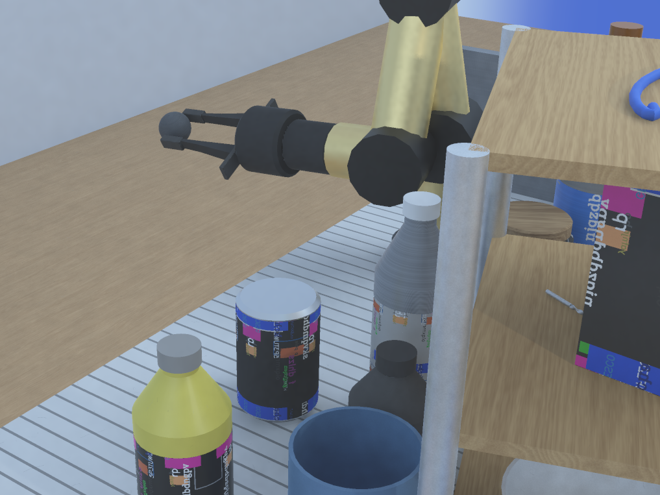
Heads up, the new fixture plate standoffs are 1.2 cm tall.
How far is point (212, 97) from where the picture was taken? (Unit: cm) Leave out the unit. 400.2
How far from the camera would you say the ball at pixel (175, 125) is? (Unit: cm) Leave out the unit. 114.9
